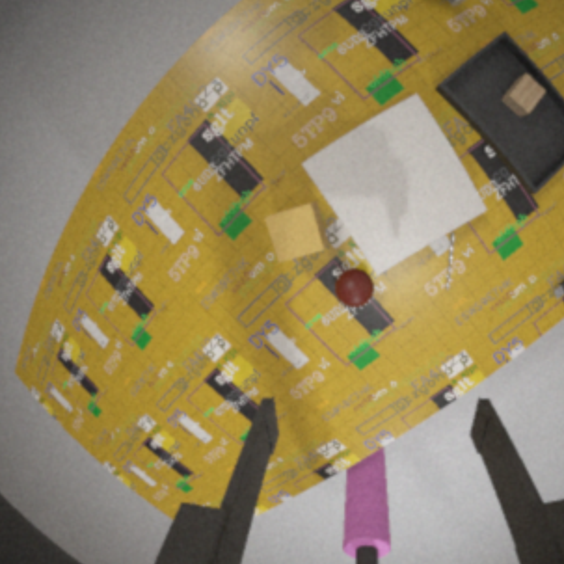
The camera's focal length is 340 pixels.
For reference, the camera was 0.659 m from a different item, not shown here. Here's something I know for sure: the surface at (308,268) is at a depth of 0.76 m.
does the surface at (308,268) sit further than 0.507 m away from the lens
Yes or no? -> yes
